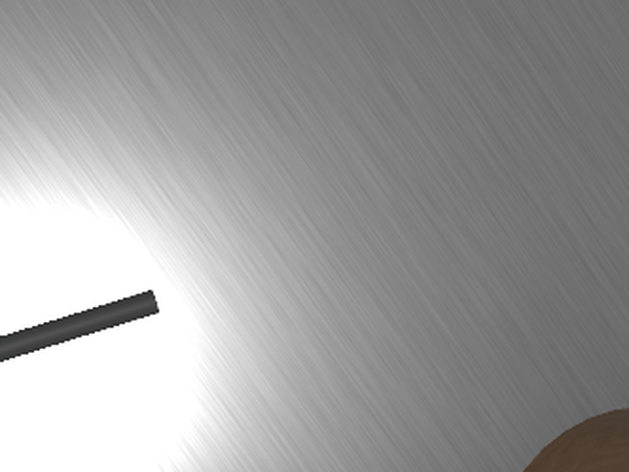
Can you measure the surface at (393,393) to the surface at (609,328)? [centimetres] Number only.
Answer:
4.5
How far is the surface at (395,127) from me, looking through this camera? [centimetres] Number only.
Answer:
17.6
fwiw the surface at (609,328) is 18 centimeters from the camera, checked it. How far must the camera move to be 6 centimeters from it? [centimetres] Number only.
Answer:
12
